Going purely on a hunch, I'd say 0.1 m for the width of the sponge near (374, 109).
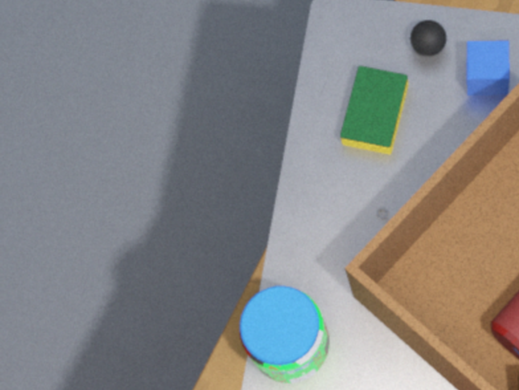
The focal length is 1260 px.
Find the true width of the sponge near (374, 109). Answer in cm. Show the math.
Depth ≈ 143.4 cm
Endpoints: (349, 103), (400, 116)
Apparent size = sqrt((400 - 349)^2 + (116 - 103)^2) = 53 px
Actual size = depth * apparent size / focal length = 143.4 * 53 / 1260 = 6.0 cm
